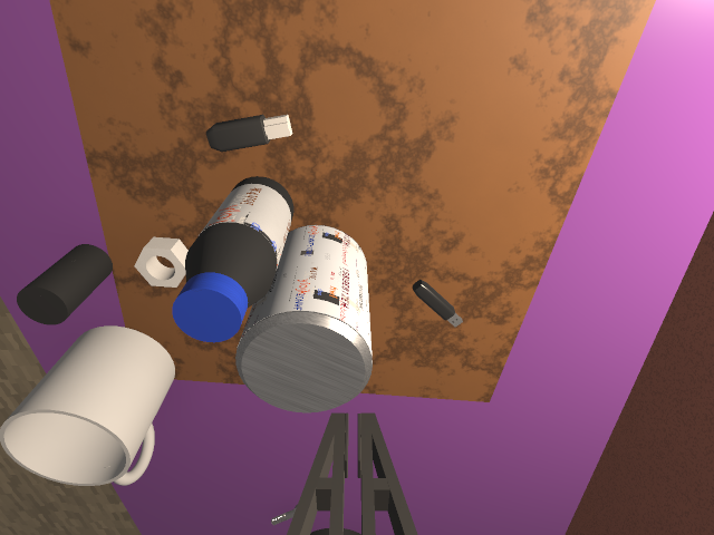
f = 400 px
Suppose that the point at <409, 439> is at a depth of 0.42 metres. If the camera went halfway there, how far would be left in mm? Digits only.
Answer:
210
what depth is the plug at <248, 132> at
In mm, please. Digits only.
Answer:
243
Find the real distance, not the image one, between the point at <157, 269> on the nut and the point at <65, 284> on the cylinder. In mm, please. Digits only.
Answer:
57
